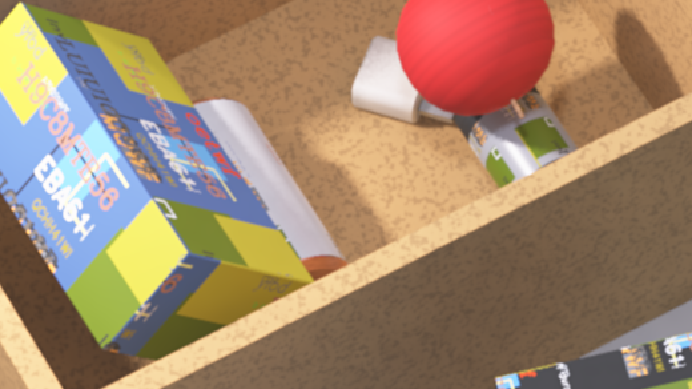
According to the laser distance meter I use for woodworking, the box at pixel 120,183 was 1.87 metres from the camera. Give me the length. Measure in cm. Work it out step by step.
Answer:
Depth = 187.0 cm (from the question)
Edges: (6, 19), (218, 329)
Apparent size = √((218 − 6)² + (329 − 19)²) = 376 px
Focal length ≈ 5210 px
True size = depth × apparent size ÷ focal length = 187.0 × 376 ÷ 5210 = 13.5 cm
